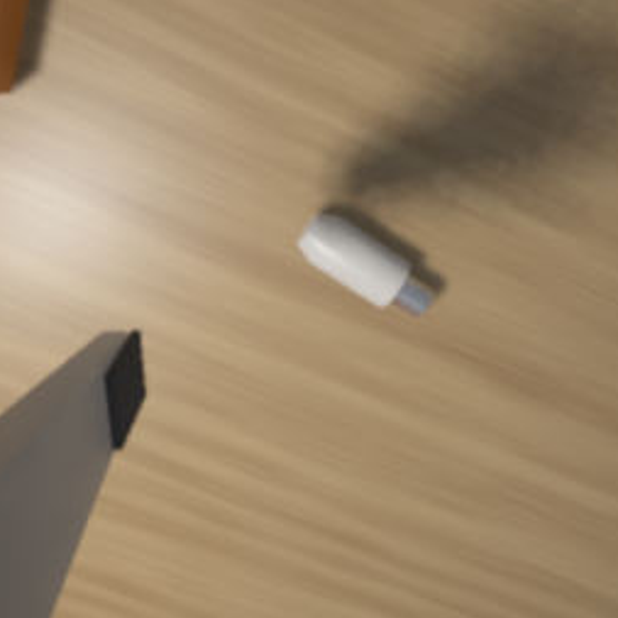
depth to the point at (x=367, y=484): 25.8 centimetres
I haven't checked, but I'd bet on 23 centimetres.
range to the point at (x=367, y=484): 25.8 centimetres
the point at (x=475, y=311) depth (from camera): 23.3 centimetres
